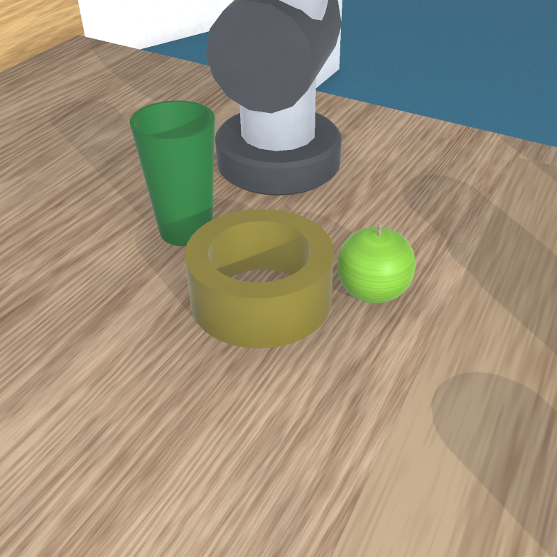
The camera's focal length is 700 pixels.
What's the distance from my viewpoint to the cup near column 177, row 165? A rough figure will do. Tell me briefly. Depth: 55 cm.
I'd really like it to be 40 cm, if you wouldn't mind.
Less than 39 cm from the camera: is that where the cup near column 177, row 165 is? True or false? False
